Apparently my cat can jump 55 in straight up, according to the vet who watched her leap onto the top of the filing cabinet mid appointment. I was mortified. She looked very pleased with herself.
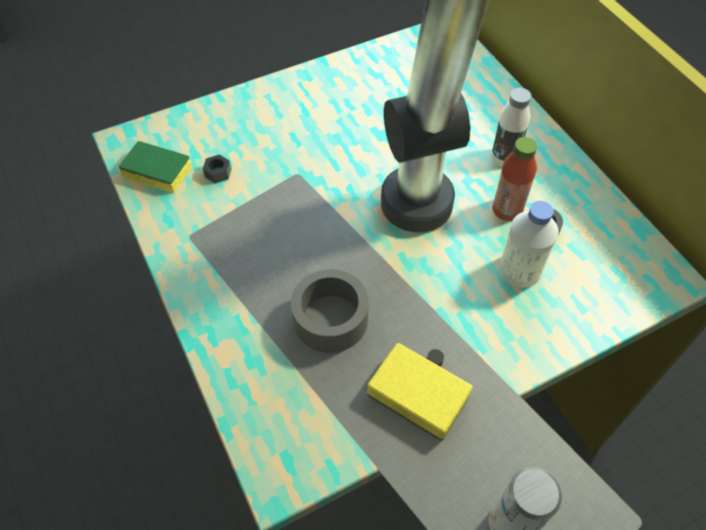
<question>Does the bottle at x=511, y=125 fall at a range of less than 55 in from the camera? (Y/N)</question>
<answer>Y.</answer>
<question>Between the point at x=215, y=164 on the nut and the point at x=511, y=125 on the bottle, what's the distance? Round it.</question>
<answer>18 in.</answer>
